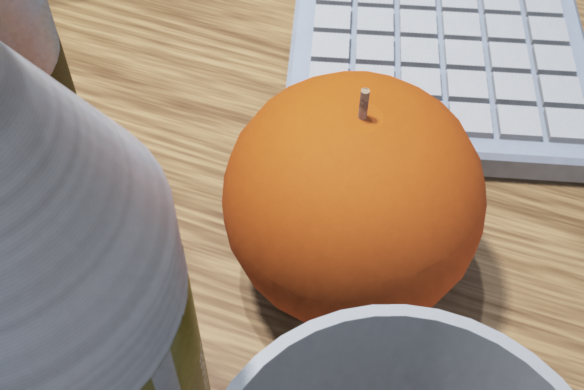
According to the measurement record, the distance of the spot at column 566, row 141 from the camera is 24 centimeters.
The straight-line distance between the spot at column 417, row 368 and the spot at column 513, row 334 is 7.4 centimeters.
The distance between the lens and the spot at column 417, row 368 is 14.8 centimeters.
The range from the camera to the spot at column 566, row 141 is 24 centimeters.
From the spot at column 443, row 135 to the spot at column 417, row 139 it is 0.9 centimeters.
